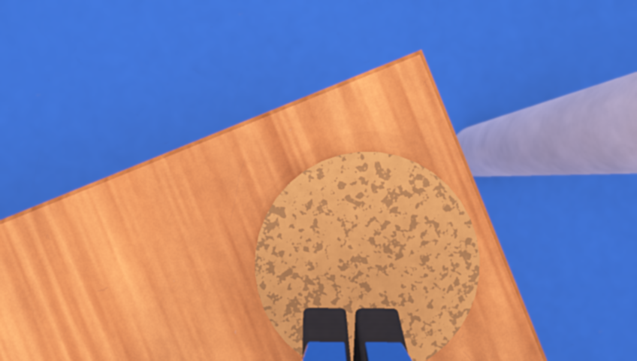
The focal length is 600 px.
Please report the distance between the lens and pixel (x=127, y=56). 41.6 inches
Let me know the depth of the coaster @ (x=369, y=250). 9.9 inches
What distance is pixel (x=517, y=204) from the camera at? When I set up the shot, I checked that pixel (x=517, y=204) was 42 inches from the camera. 42 inches
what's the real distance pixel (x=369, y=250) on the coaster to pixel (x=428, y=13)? 35.2 inches
